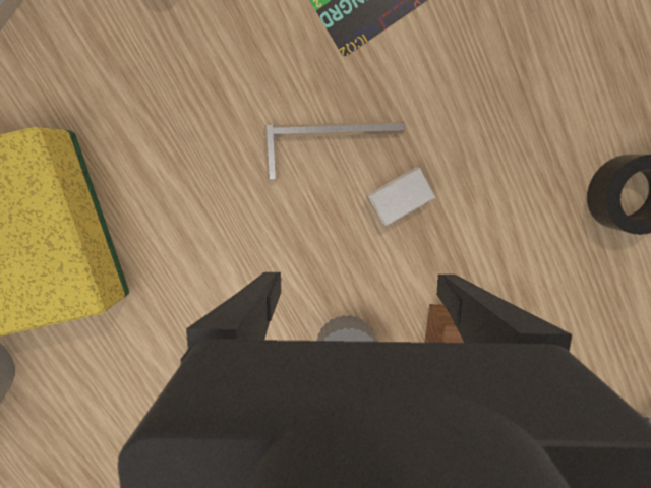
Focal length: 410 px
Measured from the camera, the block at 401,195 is 9.9in away.
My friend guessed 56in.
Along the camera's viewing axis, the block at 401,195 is 9.9in out.
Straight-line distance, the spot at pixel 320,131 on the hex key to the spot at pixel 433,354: 7.7in.
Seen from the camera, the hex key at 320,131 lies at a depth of 9.9in.
